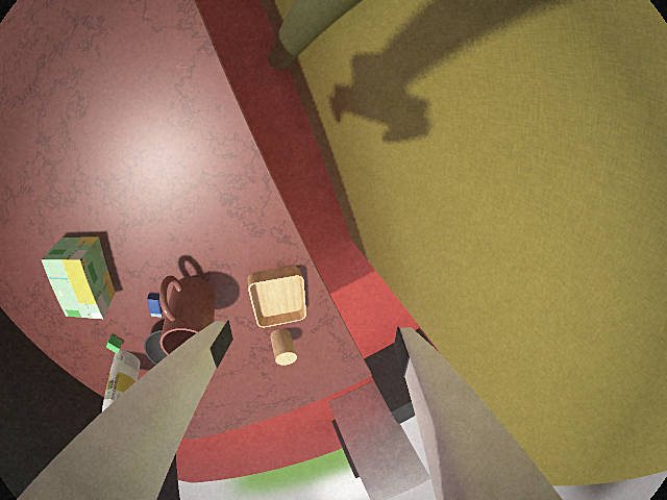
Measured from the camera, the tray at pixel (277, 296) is 405 mm away.
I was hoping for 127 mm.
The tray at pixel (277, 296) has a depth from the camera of 405 mm.
